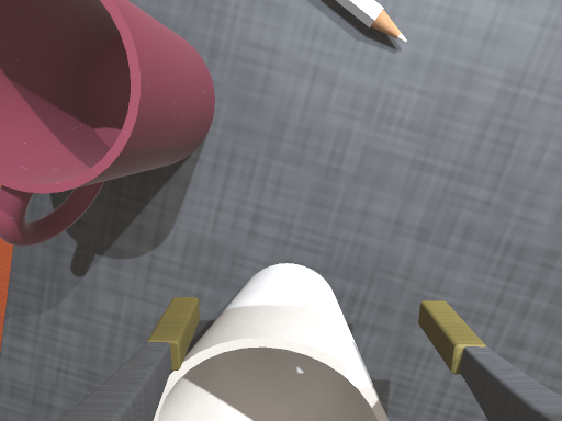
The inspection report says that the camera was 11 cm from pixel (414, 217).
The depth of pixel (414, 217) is 11 cm.
